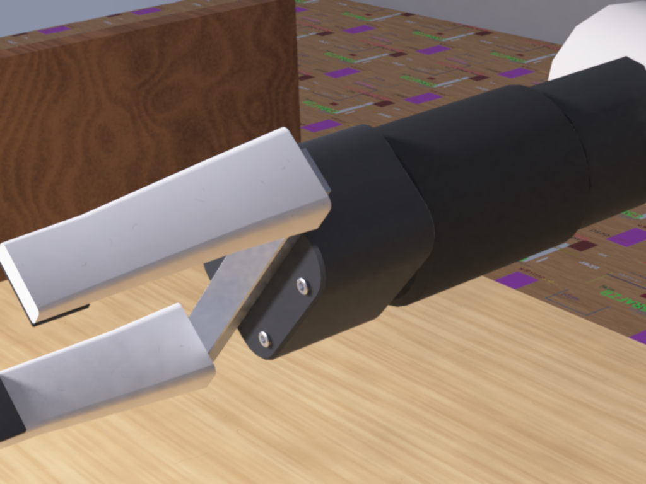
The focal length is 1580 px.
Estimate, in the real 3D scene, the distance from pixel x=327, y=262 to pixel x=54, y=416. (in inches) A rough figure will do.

4

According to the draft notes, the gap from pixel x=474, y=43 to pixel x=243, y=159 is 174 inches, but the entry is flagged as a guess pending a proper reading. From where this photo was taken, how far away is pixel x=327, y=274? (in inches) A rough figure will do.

17

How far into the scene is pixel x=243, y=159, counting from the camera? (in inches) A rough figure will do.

16

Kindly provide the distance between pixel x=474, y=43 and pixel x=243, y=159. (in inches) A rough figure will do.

160

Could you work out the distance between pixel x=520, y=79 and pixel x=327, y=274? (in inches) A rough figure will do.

146

